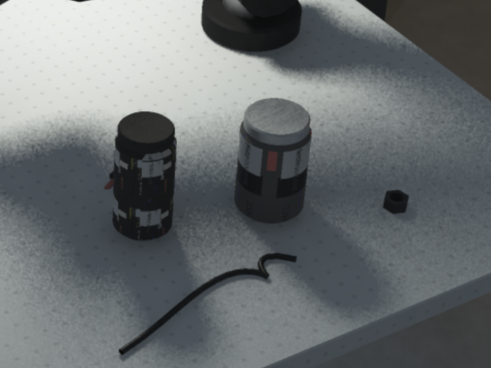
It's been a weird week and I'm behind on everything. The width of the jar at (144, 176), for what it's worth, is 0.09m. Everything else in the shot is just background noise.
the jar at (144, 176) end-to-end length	0.2m
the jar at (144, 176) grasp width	0.09m
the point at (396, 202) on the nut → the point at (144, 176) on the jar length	0.43m
